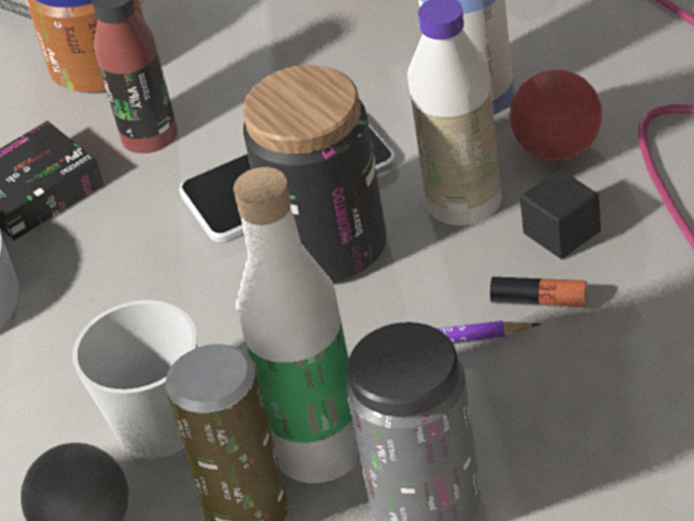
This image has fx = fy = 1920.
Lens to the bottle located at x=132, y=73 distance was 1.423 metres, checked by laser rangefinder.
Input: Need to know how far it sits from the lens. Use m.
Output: 1.423 metres
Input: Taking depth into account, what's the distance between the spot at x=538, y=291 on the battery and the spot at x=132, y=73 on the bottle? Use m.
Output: Approx. 0.353 metres
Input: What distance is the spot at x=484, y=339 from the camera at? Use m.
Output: Approx. 1.289 metres
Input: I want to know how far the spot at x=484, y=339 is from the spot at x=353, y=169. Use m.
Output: Approx. 0.144 metres
